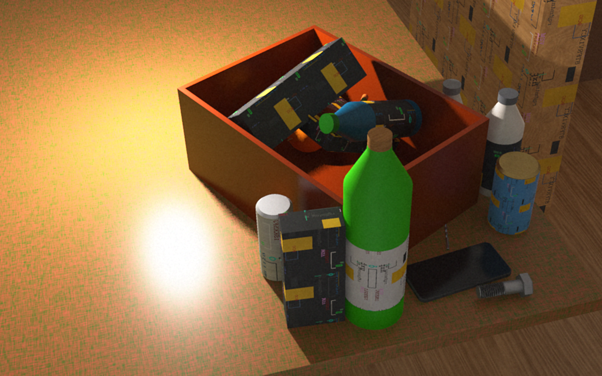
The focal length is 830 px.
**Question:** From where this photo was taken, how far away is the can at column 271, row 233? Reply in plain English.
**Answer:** Somewhere near 1181 millimetres.

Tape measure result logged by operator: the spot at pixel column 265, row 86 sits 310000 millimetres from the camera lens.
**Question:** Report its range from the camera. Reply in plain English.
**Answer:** 310000 millimetres can't be right. It looks like about 1477 millimetres.

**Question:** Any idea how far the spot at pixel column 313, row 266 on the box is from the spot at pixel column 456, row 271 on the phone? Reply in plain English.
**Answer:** They're about 258 millimetres apart.

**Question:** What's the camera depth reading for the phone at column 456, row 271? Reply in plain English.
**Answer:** I'd estimate 1242 millimetres.

